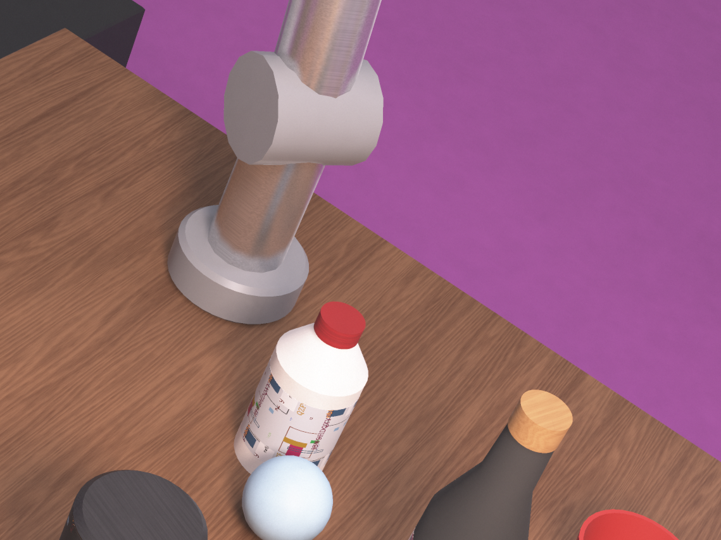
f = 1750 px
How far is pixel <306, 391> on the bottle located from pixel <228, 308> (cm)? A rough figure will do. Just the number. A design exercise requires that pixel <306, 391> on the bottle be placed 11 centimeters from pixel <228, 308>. 17
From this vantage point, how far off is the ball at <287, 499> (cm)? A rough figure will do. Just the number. 107
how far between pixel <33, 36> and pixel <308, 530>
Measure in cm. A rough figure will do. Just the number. 174
